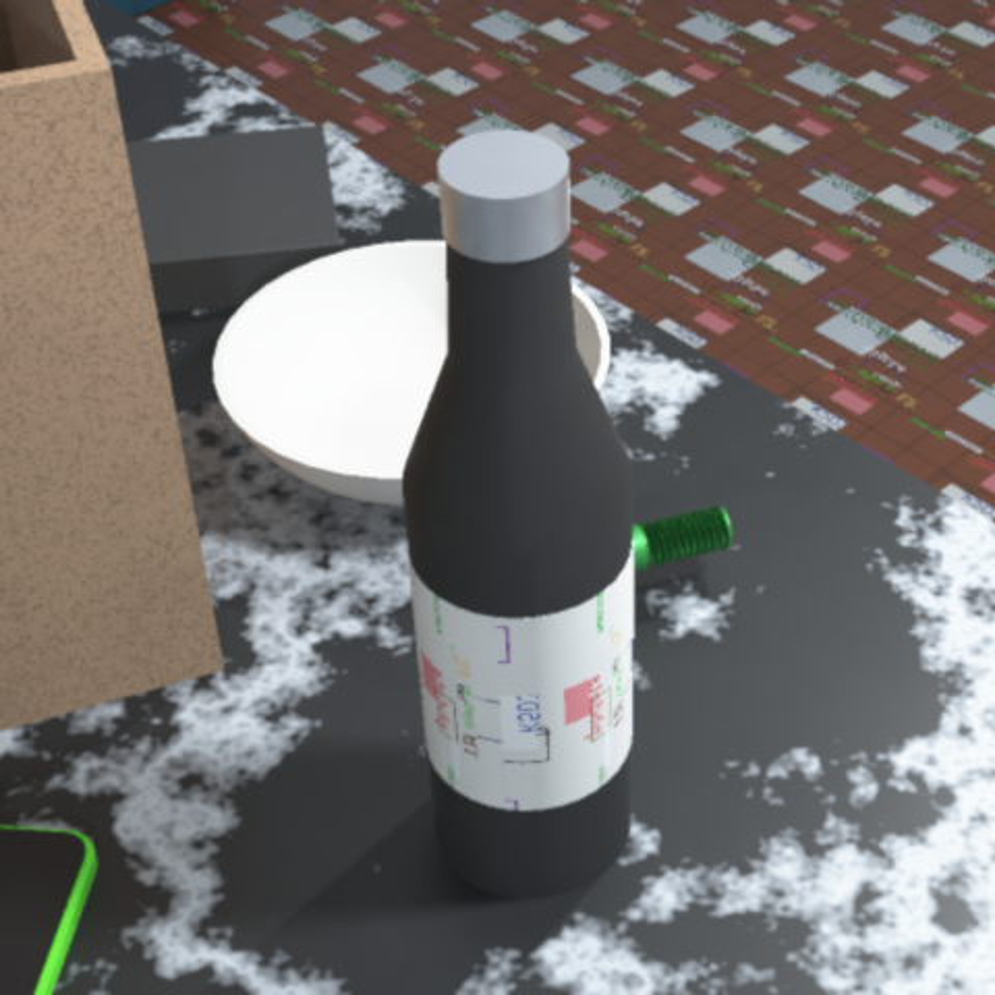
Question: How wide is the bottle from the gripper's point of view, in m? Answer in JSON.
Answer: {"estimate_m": 0.058}

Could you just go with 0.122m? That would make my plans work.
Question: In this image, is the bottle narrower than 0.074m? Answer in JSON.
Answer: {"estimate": true}

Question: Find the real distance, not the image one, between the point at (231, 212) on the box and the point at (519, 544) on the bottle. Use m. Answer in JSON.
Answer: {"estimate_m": 0.373}

